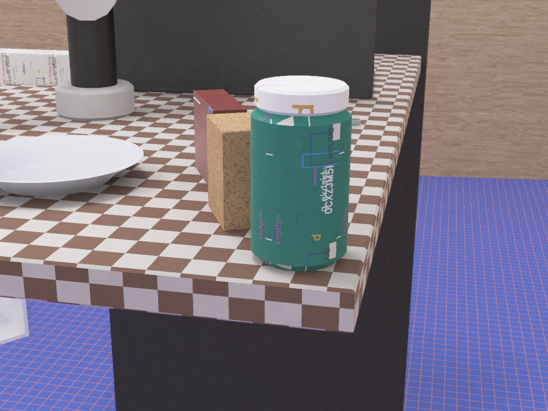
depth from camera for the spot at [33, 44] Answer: 392.5 centimetres.
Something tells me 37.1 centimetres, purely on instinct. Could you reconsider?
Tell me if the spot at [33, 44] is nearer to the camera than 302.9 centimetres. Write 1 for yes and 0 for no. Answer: 0
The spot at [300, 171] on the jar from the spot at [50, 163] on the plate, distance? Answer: 33.1 centimetres.
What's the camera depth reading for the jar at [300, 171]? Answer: 48.6 centimetres.
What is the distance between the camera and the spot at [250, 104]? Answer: 101 centimetres.
